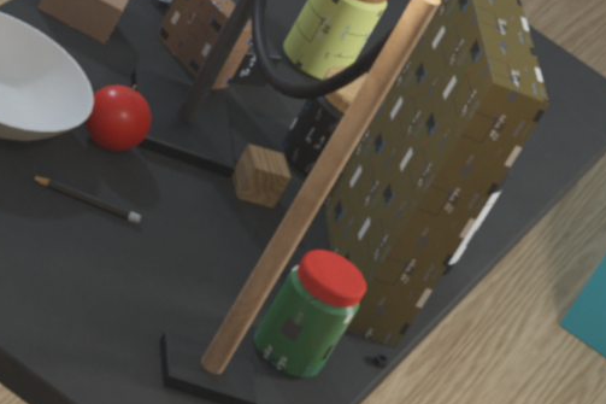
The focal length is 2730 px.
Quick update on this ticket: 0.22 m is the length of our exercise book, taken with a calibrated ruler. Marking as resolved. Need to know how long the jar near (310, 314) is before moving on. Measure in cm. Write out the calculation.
Depth ≈ 236.2 cm
Edges: (276, 369), (344, 258)
Size in pixels = √((344 - 276)² + (369 - 258)²) = 130 px
Actual size = depth · size in pixels / focal length = 236.2 · 130 / 2730 = 11.2 cm
